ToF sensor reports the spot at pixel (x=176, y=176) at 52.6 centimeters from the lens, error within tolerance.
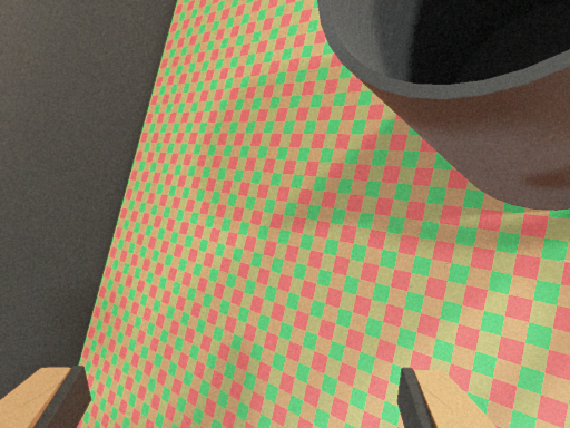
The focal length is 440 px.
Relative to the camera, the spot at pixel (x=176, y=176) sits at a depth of 52.6 centimeters.
